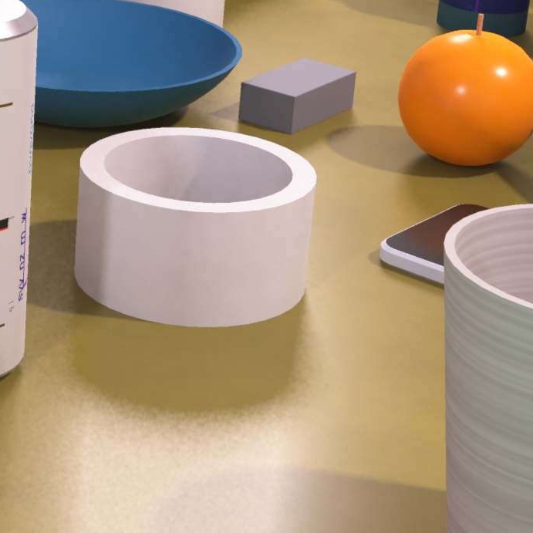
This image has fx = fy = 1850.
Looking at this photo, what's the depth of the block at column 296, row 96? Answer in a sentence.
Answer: The camera is separated from the block at column 296, row 96 by 92.2cm.
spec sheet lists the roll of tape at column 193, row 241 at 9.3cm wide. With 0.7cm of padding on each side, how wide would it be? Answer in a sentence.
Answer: That would be 10.7cm.
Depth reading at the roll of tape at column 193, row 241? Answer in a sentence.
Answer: The range from the camera to the roll of tape at column 193, row 241 is 70.5cm.
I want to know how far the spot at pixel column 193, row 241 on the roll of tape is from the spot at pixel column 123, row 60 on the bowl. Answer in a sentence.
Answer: A string stretched from the spot at pixel column 193, row 241 on the roll of tape to the spot at pixel column 123, row 60 on the bowl would measure 31.4cm.
